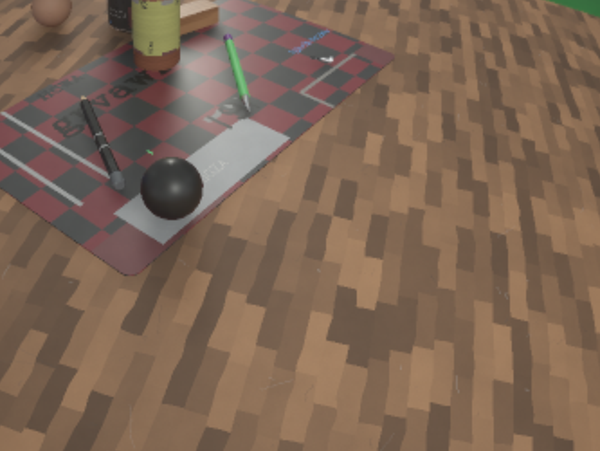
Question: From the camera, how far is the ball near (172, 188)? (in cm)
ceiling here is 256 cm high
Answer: 35

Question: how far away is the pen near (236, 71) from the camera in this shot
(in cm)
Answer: 50

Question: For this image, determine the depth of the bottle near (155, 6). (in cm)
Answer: 46

